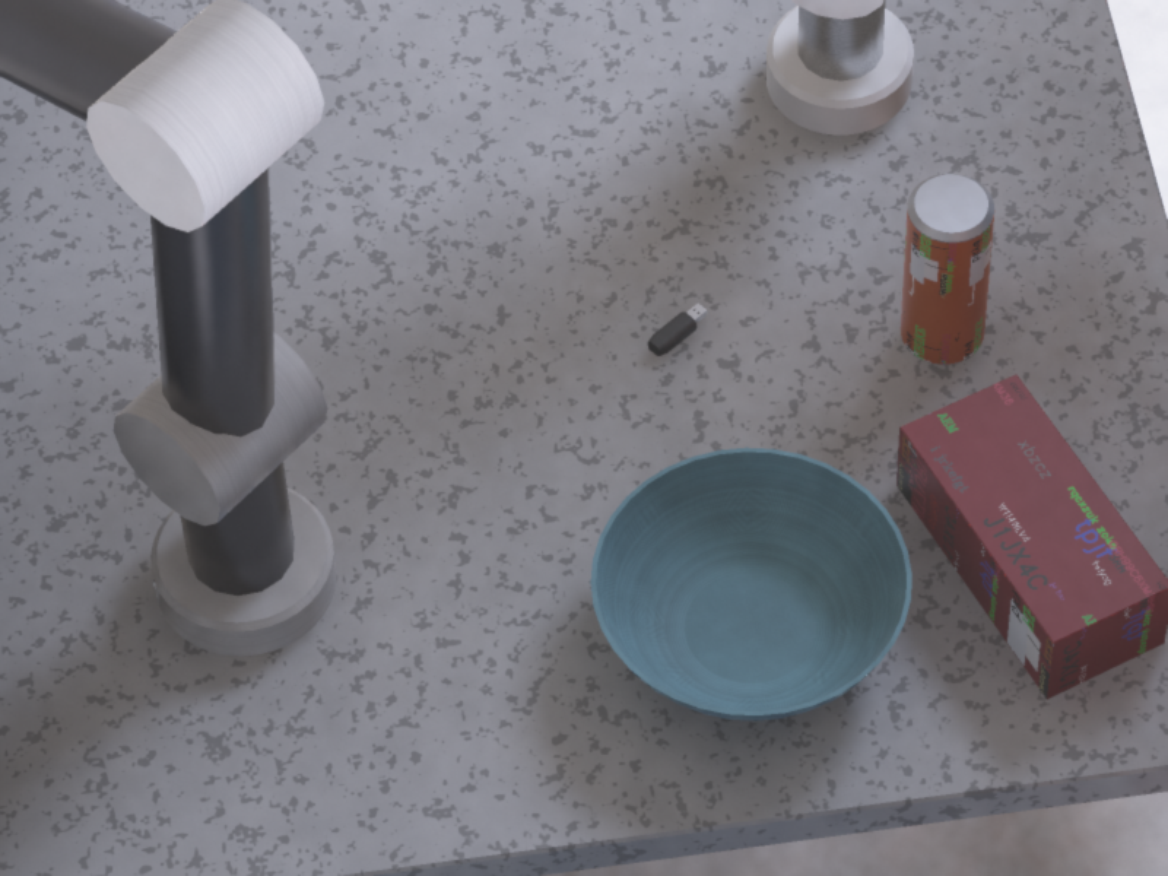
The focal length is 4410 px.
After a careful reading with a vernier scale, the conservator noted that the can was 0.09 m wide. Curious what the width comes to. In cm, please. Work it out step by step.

Actual size = 9.0 cm, as given
So the width is 9.0 cm.
